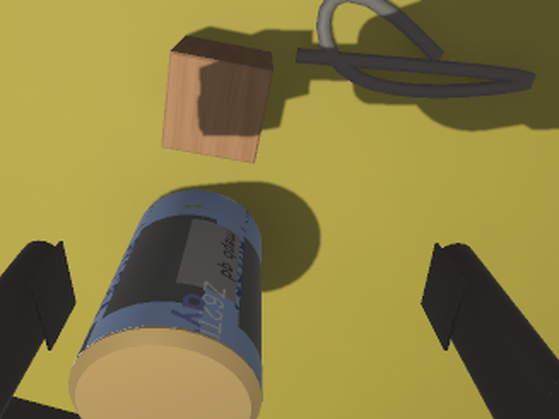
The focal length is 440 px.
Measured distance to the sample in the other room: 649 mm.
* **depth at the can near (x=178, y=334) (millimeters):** 151
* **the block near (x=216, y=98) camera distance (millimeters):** 175
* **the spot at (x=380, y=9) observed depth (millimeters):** 193
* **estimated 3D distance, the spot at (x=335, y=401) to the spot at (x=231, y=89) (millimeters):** 261
